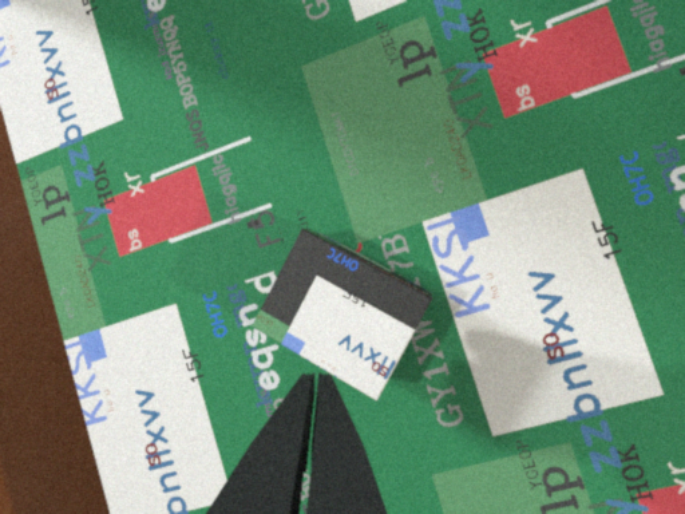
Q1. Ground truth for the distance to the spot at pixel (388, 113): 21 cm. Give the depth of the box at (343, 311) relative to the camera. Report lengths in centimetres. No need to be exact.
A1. The depth is 17 cm.

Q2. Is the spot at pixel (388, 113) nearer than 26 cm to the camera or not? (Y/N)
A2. Y

